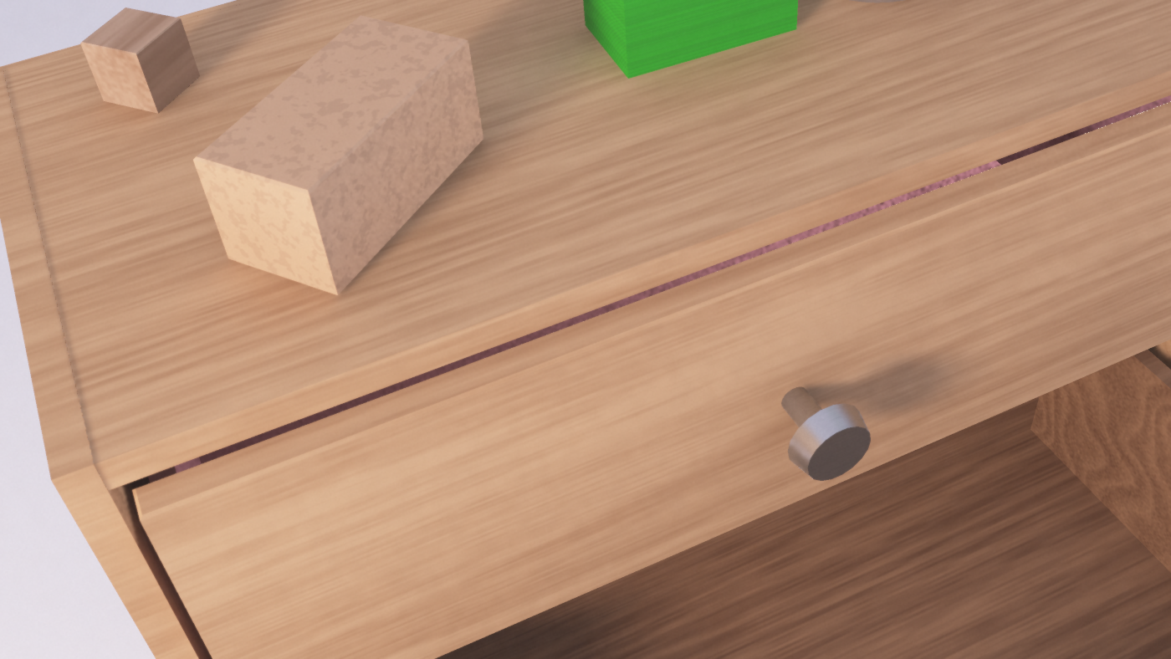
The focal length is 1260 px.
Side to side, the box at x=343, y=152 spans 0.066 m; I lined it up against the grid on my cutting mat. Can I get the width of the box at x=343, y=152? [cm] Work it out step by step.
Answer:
Physical size ≈ 6.6 cm, as given
So the width is 6.6 cm.
